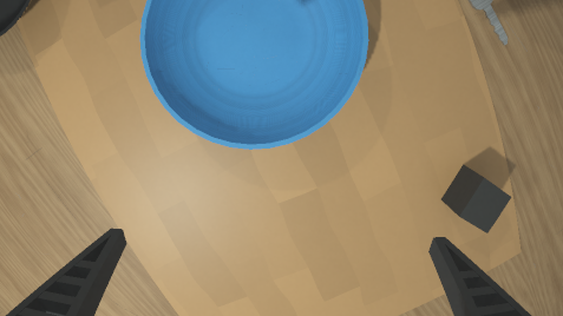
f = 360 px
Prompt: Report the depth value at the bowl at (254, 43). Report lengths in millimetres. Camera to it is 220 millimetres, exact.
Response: 220 mm

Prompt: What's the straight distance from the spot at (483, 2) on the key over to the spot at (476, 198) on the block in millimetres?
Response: 138 mm

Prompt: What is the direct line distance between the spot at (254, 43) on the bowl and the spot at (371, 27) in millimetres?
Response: 76 mm

